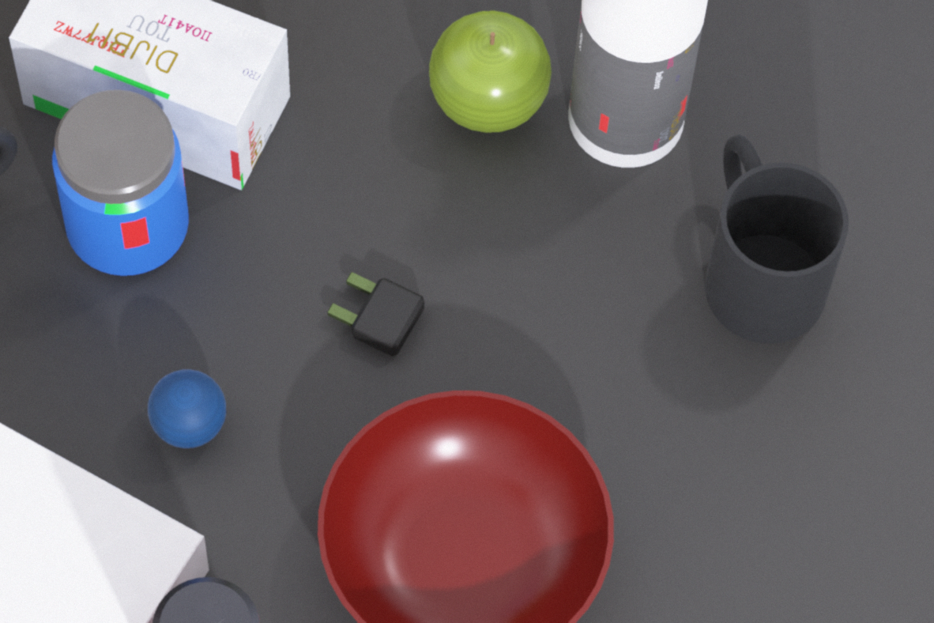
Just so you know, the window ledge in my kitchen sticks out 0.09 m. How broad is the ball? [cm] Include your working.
Depth: about 163.6 cm
Endpoints: (148, 408), (225, 408)
Span in pixels = 225 - 148 = 77 px
Focal length: about 3030 px
True span = depth * span in pixels / focal length = 163.6 * 77 / 3030 = 4.2 cm
